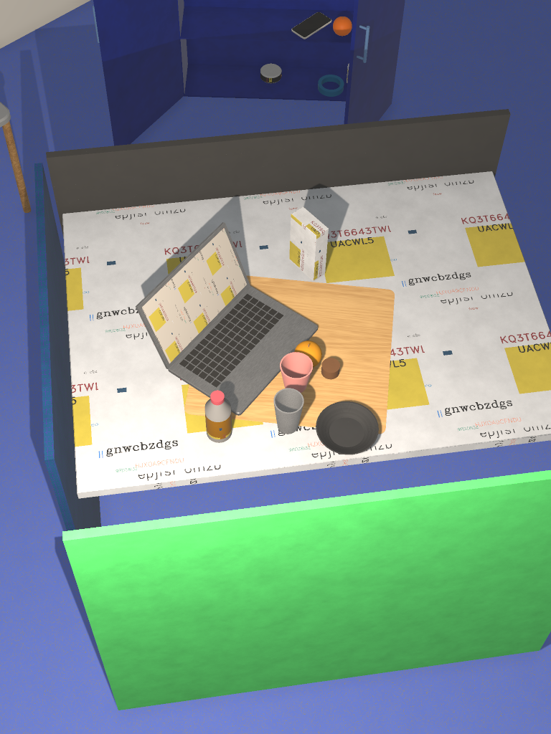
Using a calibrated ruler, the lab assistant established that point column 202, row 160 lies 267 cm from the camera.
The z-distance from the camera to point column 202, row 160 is 267 cm.
